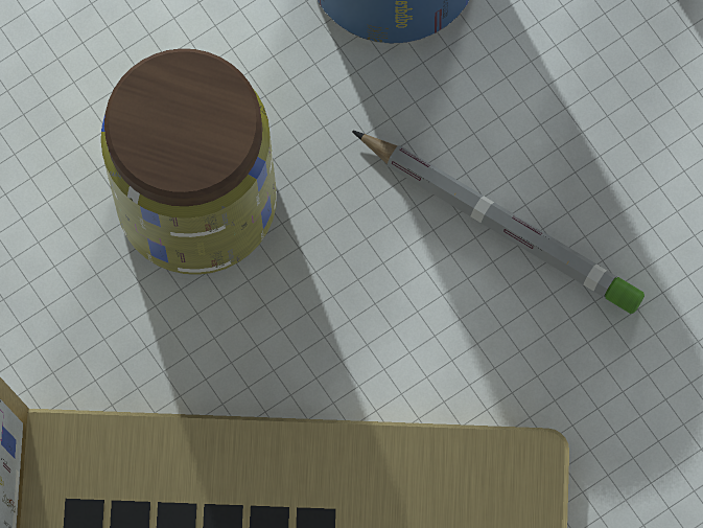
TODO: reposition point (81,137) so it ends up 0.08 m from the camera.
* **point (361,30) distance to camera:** 1.68 m.
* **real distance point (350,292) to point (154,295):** 0.08 m.
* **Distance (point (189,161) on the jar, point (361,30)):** 0.15 m.
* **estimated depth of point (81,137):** 1.68 m.
